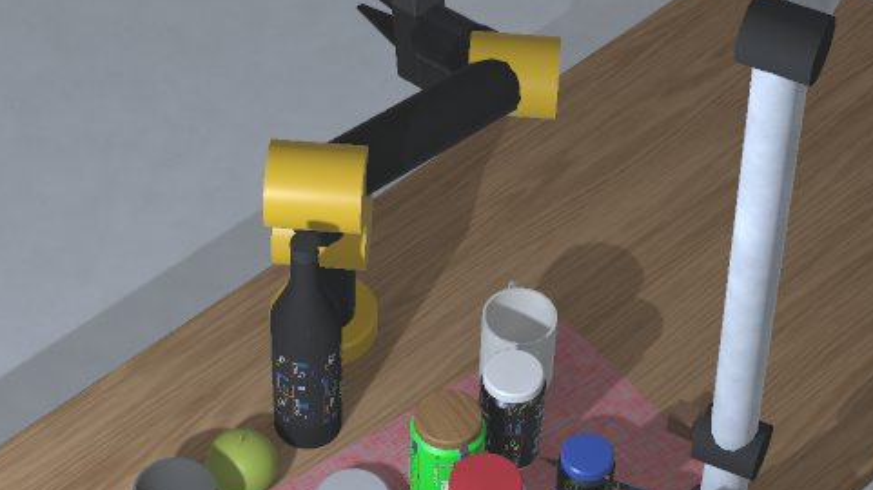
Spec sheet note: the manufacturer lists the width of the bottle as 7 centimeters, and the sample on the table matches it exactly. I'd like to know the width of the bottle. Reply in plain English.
The width across the bottle works out to 7 centimeters.
